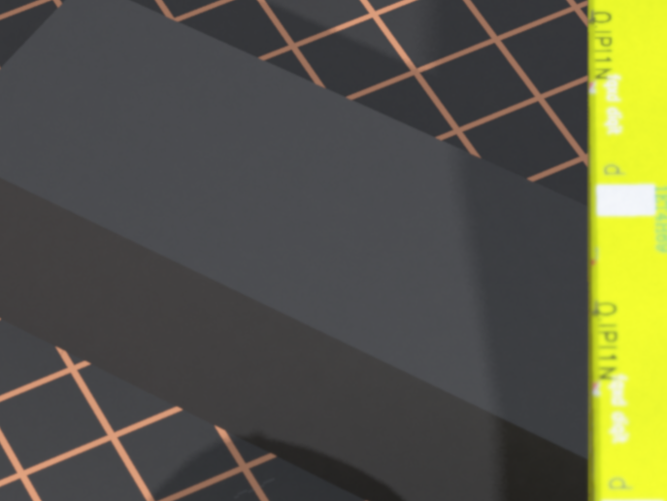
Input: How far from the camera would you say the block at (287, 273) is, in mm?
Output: ~661 millimetres
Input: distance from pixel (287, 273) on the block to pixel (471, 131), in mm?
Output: ~89 millimetres
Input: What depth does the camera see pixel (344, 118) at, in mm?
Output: ~683 millimetres
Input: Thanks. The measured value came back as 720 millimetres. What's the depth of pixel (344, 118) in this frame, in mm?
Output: 720 millimetres
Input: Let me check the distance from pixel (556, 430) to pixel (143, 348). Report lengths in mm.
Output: ~95 millimetres
